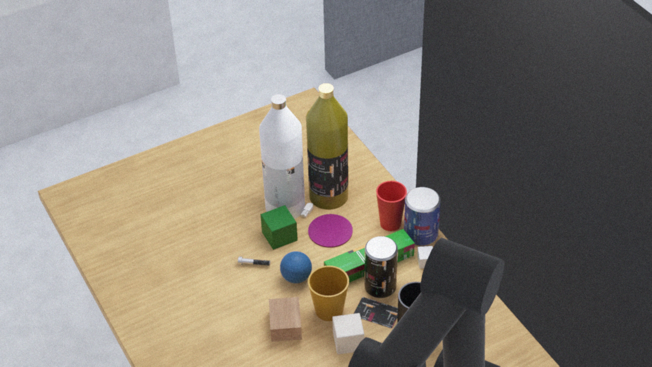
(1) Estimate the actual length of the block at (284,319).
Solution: It's about 0.09m long.
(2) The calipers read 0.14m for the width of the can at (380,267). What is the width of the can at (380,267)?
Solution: You said it's 0.14m.
